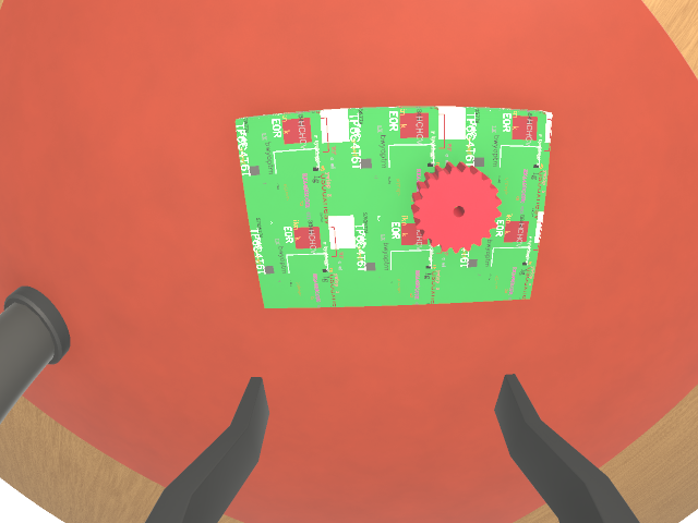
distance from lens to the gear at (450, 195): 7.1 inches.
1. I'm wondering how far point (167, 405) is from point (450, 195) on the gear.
11.4 inches
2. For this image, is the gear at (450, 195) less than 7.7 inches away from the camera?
yes
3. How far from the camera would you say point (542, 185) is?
7.4 inches
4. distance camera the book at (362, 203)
7.8 inches
